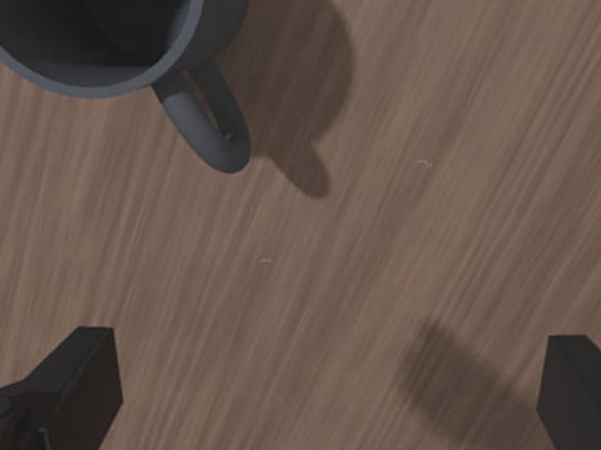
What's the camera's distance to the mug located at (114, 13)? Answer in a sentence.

The camera depth at the mug located at (114, 13) is 222 mm.

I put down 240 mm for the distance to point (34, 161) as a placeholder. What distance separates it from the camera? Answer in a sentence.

Point (34, 161) is at a depth of 249 mm.

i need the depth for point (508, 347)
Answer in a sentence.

Seen from the camera, point (508, 347) lies at a depth of 264 mm.

